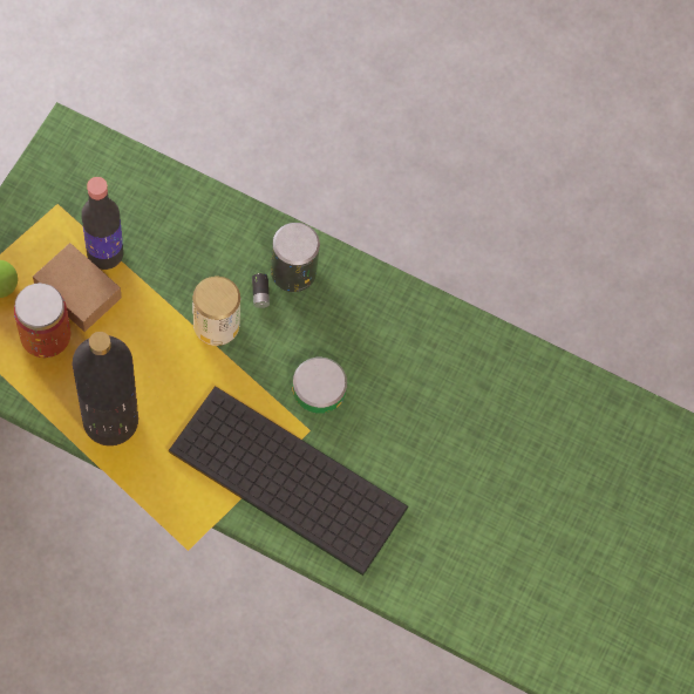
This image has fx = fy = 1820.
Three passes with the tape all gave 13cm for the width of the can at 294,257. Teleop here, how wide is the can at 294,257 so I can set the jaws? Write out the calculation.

True span = 13.0 cm (as stated)
So the width is 13.0 cm.
